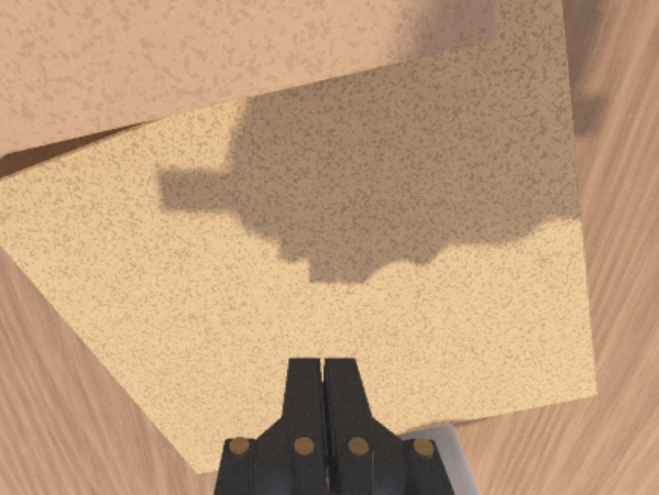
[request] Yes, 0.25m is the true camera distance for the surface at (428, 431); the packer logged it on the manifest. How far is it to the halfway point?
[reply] 0.125m.
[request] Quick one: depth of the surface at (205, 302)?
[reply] About 0.181m.
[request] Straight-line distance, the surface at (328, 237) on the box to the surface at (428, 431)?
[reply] About 0.134m.
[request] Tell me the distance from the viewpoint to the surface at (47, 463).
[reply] About 0.308m.
